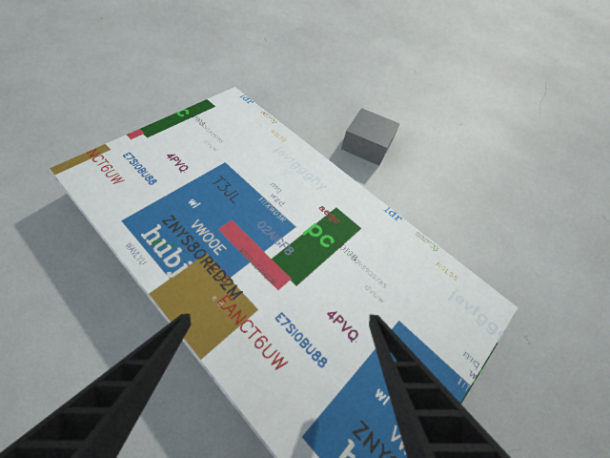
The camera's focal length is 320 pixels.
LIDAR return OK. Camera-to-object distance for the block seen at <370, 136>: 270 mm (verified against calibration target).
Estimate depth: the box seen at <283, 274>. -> around 188 mm
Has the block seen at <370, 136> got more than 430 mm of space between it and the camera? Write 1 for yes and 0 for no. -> 0
